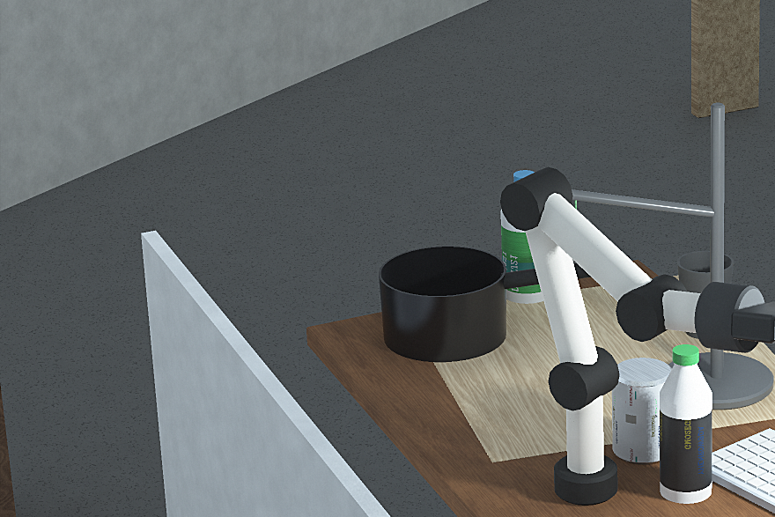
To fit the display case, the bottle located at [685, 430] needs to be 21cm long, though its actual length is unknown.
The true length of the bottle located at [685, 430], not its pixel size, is 19cm.
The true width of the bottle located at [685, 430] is 6cm.
